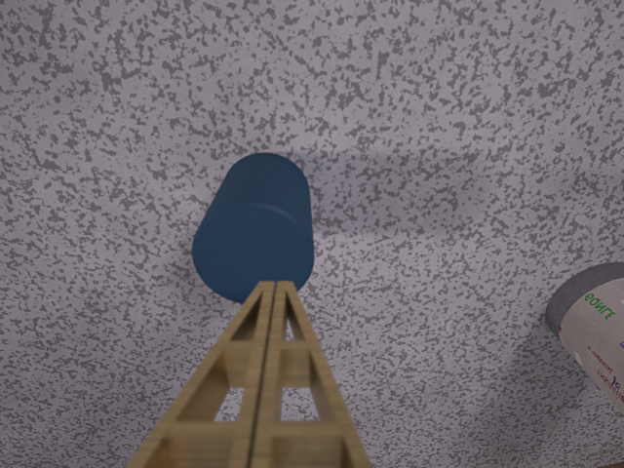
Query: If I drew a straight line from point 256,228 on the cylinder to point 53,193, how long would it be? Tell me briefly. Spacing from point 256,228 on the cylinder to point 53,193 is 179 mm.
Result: Measured point to point, point 256,228 on the cylinder and point 53,193 are 179 mm apart.
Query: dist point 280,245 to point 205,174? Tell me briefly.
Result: Measured in 3D, the distance from point 280,245 to point 205,174 is 105 mm.
